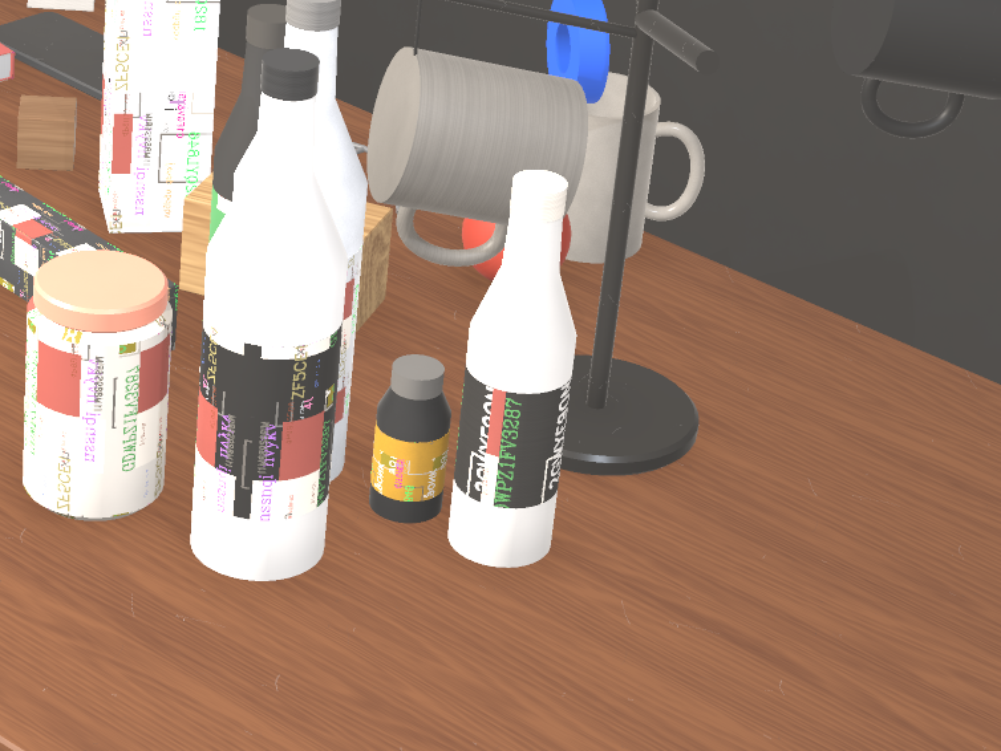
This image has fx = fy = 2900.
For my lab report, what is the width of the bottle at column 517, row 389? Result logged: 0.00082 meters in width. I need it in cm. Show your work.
0.00082 meters can't be right, so I'll go by the picture.
Distance from the camera: about 161.0 cm
Edge pixels: (467, 362), (571, 374)
Apparent span = sqrt((571 - 467)^2 + (374 - 362)^2) = 105 px
Physical span = distance from the camera * apparent span / focal length = 161.0 * 105 / 2900 = 5.8 cm
